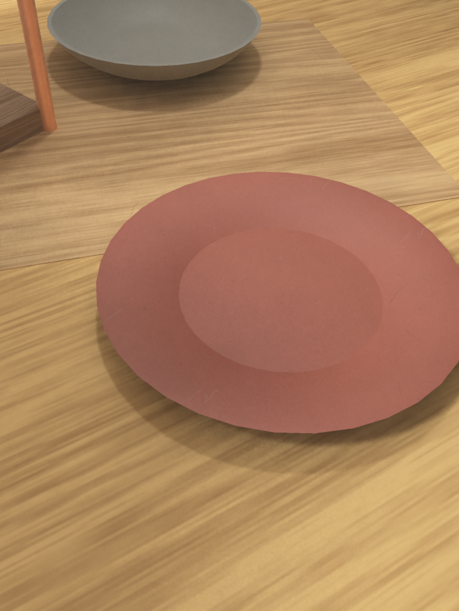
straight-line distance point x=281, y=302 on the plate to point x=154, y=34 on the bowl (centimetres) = 31.3
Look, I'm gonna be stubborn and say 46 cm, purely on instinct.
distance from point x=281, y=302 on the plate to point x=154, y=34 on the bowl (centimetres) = 31.3
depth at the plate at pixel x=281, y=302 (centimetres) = 31.2
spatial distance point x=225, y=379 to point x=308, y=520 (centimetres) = 6.5
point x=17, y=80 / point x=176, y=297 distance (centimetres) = 25.8
